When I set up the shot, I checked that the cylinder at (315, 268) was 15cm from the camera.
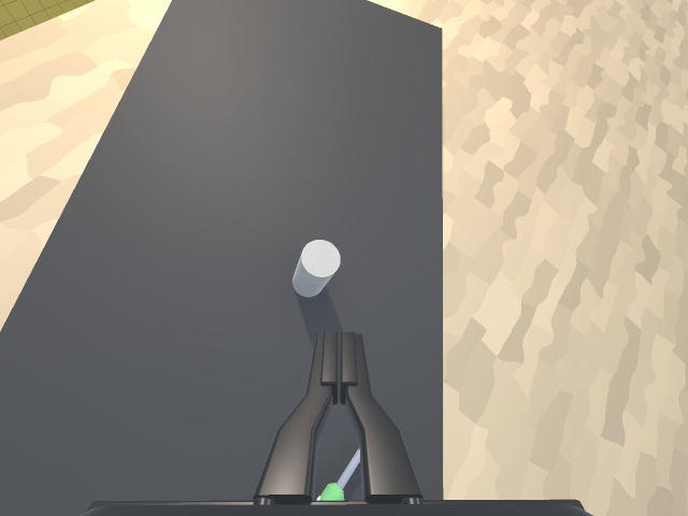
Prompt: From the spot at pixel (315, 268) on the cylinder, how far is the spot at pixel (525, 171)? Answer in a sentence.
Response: As the crow flies, the spot at pixel (315, 268) on the cylinder to the spot at pixel (525, 171) is 23.5cm.

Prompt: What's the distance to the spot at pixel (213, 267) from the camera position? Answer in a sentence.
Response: Seen from the camera, the spot at pixel (213, 267) lies at a depth of 18.2cm.

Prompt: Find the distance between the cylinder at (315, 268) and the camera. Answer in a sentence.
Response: The z-distance from the camera to the cylinder at (315, 268) is 15cm.

